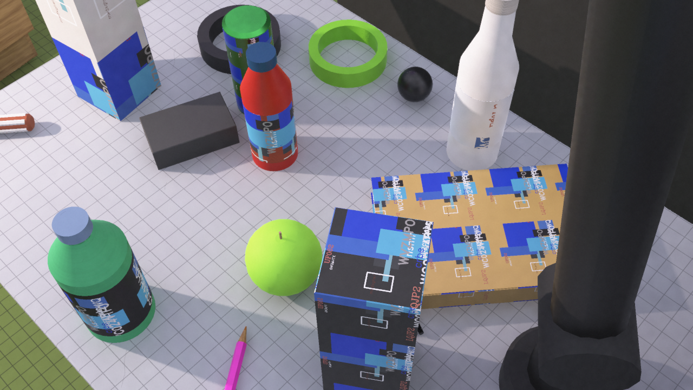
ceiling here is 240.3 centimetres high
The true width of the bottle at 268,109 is 5.2 centimetres.
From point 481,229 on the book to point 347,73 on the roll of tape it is 26.9 centimetres.
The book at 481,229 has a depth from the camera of 76.2 centimetres.
